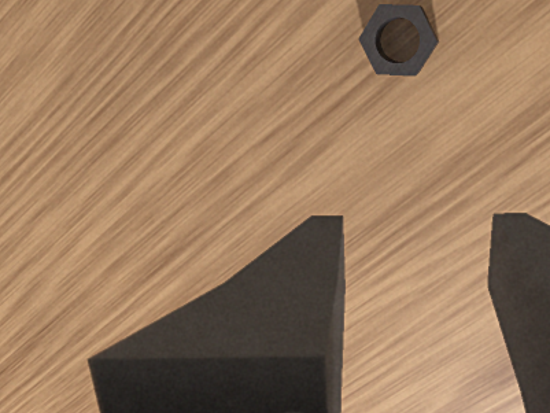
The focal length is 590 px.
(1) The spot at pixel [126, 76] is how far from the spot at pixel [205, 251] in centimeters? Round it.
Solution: They're about 6 cm apart.
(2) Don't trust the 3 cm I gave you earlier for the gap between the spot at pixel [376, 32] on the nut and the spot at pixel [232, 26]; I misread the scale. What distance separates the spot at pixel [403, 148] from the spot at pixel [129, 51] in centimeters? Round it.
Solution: Estimated: 9 cm.
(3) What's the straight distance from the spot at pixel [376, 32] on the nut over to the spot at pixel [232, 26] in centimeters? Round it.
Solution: About 5 cm.
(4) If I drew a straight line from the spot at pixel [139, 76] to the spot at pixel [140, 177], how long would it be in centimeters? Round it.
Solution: Roughly 3 cm in a straight line.
